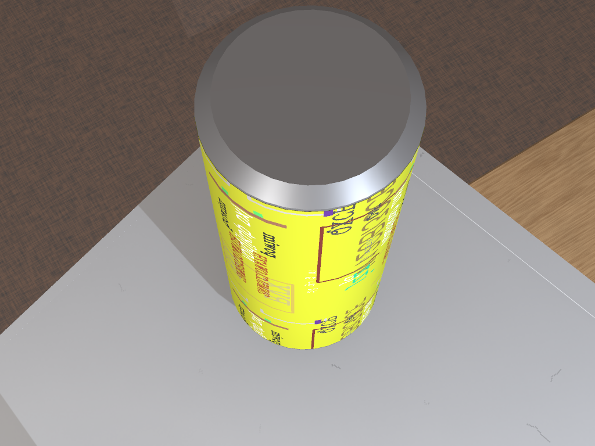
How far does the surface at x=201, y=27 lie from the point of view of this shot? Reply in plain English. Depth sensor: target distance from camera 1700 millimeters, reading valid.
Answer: The camera sees the surface at x=201, y=27 at a depth of 1700 millimeters.
